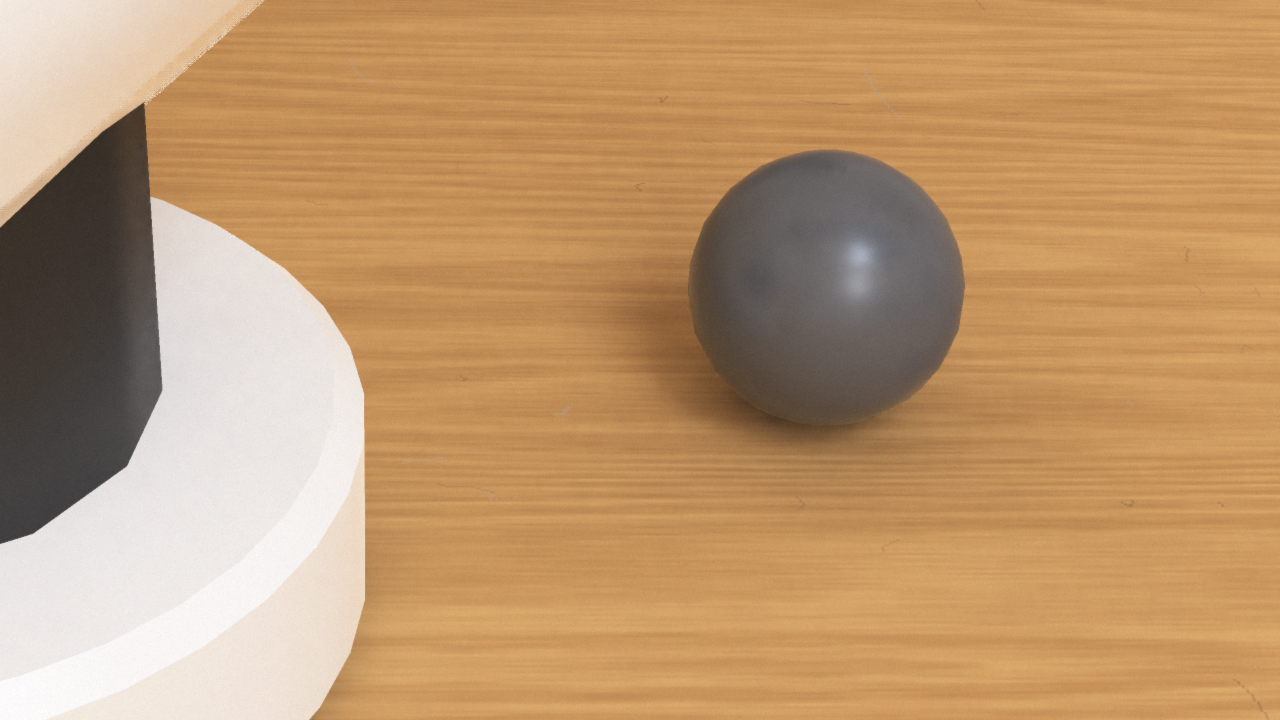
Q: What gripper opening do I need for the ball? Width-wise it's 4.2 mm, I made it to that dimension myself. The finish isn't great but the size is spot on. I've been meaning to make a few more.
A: It looks closer to 4.2cm, so I'd double-check that 4.2 mm.
